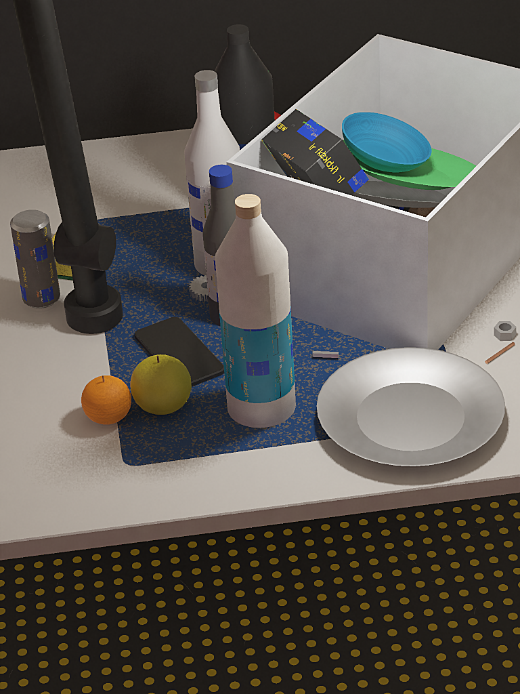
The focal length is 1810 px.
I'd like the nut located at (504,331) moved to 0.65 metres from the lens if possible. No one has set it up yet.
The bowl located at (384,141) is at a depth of 2.51 metres.
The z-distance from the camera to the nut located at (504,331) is 2.39 metres.
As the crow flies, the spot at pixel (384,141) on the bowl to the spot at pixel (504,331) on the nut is 0.33 metres.
